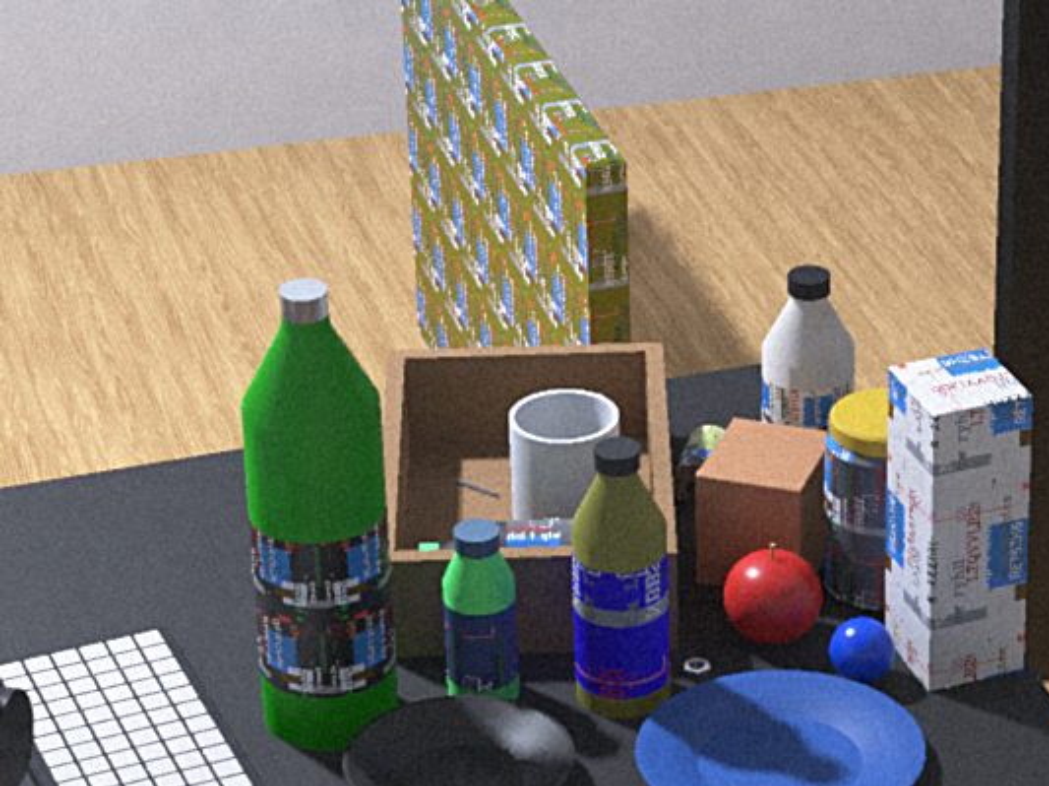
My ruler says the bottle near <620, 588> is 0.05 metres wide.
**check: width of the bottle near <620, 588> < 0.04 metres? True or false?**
False.

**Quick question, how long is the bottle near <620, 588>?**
0.16 metres.

